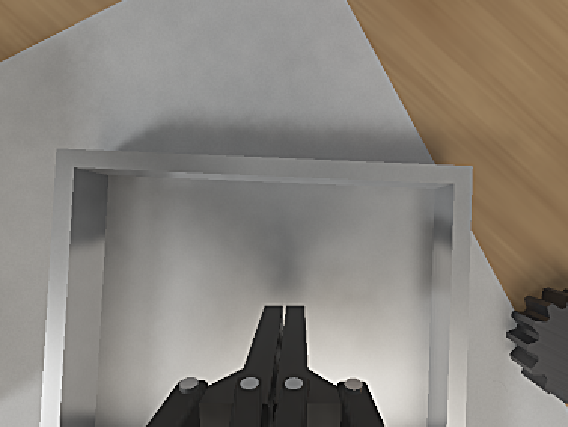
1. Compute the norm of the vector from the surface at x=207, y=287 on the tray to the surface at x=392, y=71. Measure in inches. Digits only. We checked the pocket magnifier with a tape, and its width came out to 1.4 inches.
4.6
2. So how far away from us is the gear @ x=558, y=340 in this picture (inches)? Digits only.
6.1
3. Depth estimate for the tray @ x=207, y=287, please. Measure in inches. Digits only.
7.1
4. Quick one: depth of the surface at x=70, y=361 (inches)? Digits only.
6.4
